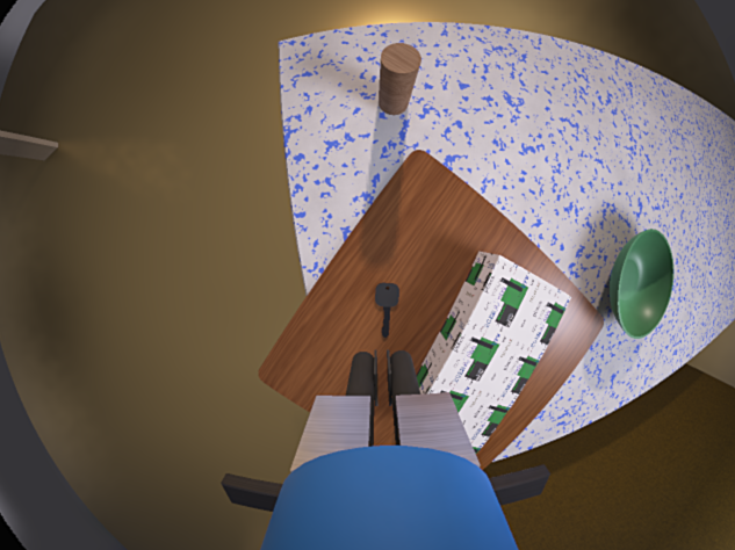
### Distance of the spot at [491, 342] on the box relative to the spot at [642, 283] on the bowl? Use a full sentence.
Measured in 3D, the distance from the spot at [642, 283] on the bowl to the spot at [491, 342] on the box is 0.283m.

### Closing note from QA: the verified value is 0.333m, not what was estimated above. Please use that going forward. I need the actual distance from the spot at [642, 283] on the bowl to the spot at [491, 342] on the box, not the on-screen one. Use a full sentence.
Measured in 3D, the distance from the spot at [642, 283] on the bowl to the spot at [491, 342] on the box is 0.333m.

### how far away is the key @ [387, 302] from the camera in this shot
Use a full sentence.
Along the camera's viewing axis, the key @ [387, 302] is 0.325m out.

